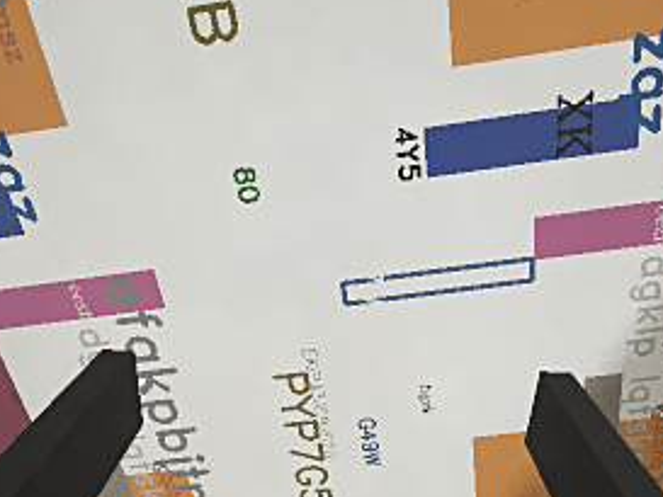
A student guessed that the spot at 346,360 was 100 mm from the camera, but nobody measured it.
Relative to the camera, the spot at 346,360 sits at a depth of 170 mm.
